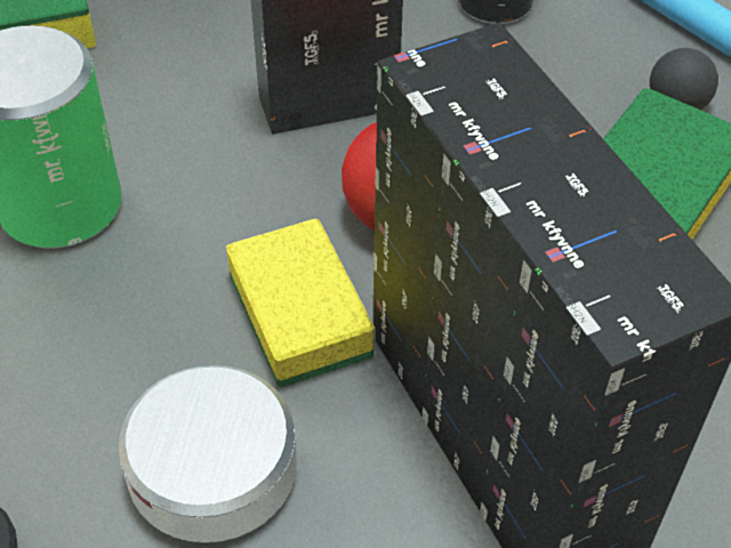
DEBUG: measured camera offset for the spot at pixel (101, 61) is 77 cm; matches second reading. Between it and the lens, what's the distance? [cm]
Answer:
77 cm
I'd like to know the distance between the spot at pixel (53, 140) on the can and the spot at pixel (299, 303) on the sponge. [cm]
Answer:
15.2 cm
